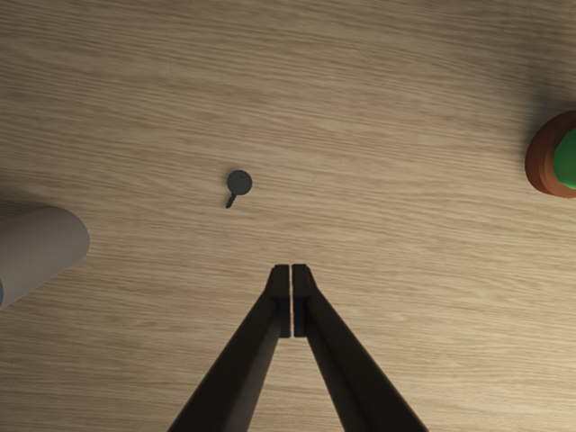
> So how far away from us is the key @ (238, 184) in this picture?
11.3 inches
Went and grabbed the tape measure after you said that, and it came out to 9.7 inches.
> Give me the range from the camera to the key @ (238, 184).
9.7 inches
